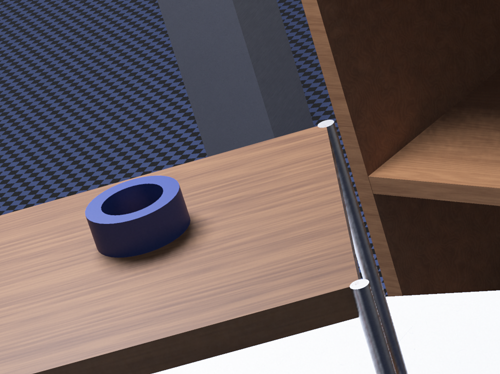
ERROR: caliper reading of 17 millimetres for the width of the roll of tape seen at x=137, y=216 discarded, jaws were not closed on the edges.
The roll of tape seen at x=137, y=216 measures 48 millimetres across.
